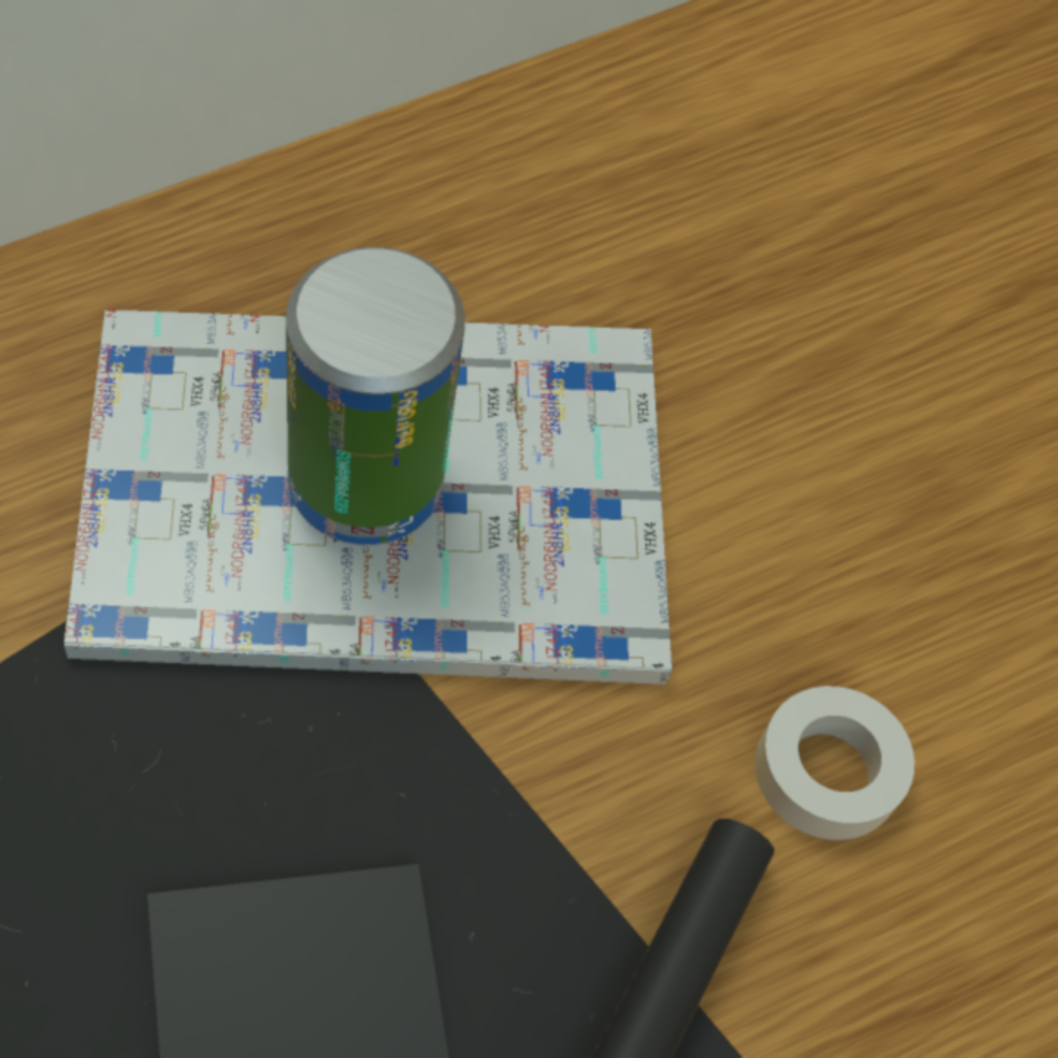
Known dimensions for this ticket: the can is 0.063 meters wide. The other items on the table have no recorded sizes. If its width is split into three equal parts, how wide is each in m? 0.021 meters
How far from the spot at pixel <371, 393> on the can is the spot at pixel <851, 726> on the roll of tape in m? around 0.24 meters
